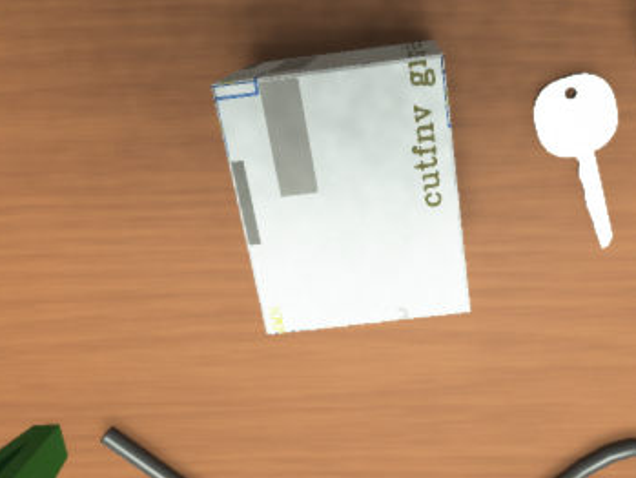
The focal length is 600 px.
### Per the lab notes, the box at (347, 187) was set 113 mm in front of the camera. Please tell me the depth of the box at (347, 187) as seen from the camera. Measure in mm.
113 mm.

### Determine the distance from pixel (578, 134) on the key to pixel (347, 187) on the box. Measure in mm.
59 mm.

